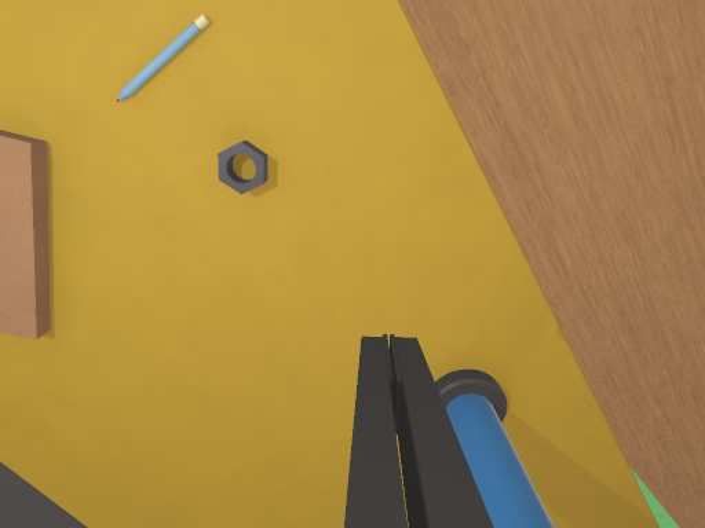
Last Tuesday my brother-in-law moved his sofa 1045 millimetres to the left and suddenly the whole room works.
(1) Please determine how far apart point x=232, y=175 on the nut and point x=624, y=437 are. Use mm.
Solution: 2102 millimetres.
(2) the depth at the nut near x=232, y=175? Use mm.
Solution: 343 millimetres.
